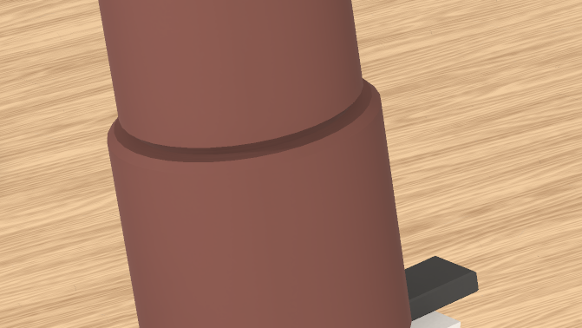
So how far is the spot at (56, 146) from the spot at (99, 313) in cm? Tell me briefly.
Around 22.5 cm, point to point.
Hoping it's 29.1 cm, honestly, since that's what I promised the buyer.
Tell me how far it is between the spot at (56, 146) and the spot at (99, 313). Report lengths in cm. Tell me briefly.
About 22.5 cm apart.
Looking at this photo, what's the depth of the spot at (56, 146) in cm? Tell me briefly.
Looks like 267.3 cm.
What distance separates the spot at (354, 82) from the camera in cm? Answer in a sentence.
The spot at (354, 82) sits about 76.1 cm away.
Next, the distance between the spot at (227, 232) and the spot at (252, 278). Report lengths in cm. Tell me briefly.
~1.3 cm
